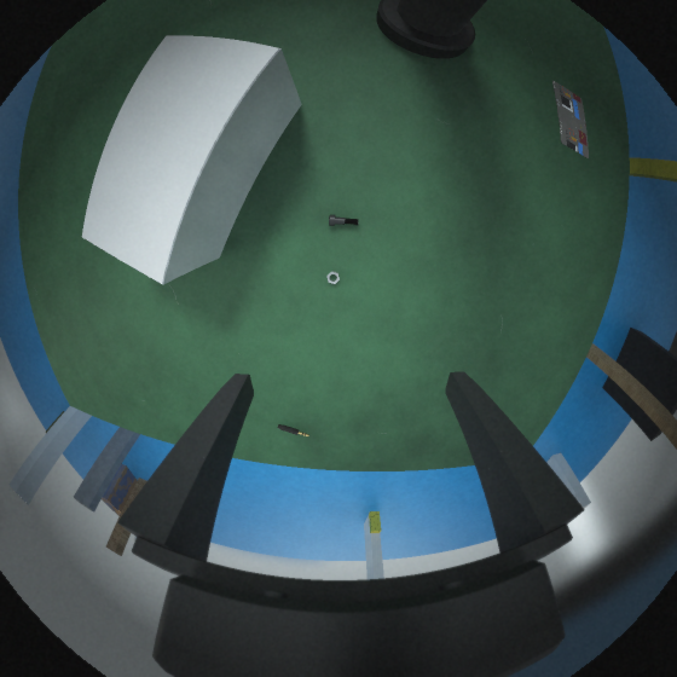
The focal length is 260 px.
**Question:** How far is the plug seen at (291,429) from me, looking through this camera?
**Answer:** roughly 11.5 inches

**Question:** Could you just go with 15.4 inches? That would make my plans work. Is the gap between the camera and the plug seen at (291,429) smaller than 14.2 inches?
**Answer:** yes

